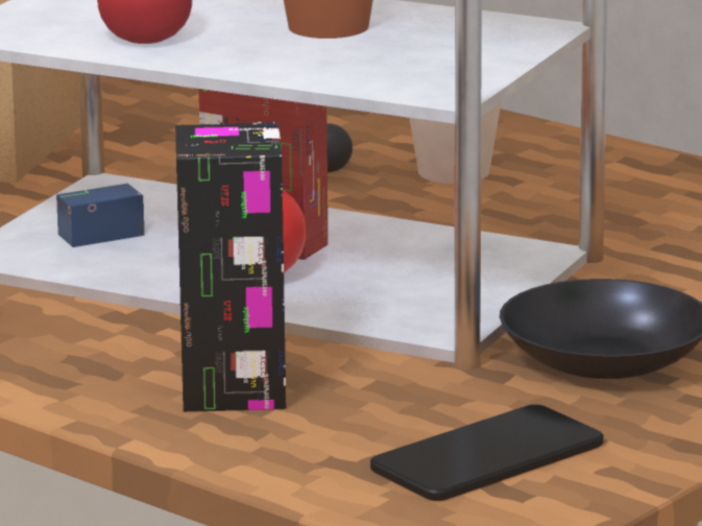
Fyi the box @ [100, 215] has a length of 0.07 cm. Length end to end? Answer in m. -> 0.07 cm can't be right. It looks like about 0.07 metres.
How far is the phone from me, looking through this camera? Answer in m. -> 2.33 metres
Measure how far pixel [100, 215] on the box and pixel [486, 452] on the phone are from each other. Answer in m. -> 0.52 metres
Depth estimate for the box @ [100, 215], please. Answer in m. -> 2.74 metres
